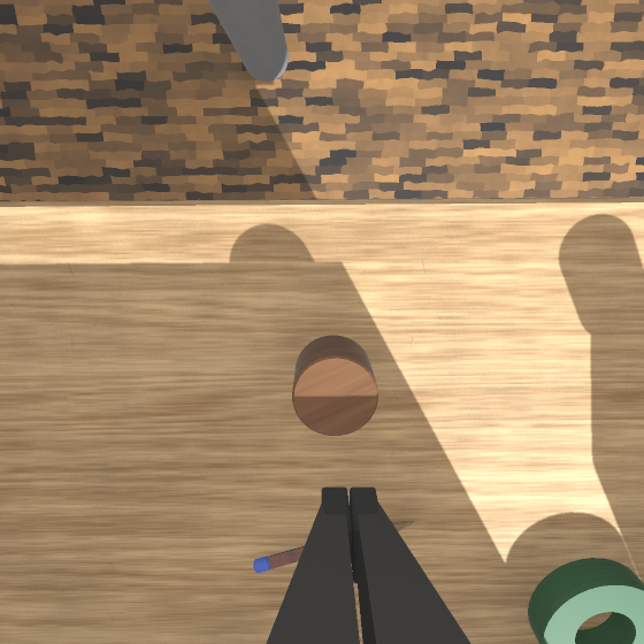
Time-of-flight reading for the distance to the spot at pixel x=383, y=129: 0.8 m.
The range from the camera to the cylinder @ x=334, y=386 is 0.16 m.
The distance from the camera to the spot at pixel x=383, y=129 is 0.8 m.
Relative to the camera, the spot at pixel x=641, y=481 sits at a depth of 0.2 m.
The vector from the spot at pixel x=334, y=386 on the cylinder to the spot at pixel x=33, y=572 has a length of 0.16 m.
